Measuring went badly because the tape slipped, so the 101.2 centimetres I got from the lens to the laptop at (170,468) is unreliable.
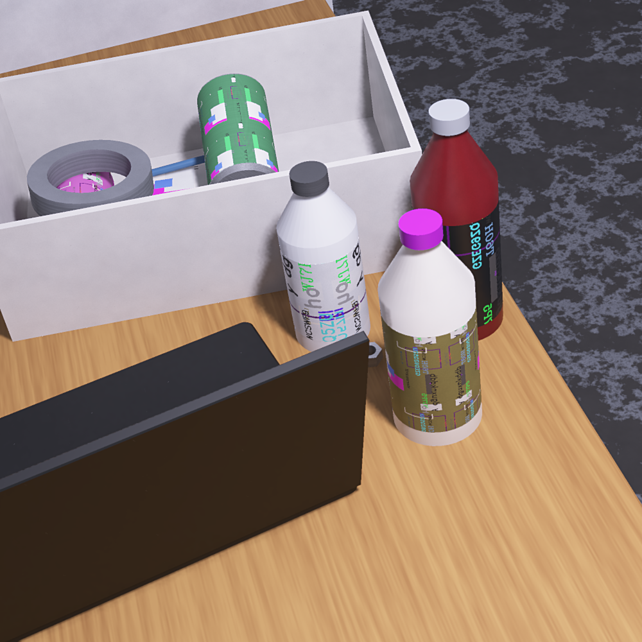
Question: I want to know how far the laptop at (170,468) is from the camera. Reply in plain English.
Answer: Estimated at 78.4 centimetres.

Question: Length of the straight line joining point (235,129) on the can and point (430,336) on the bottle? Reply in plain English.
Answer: My estimate is 35 centimetres.

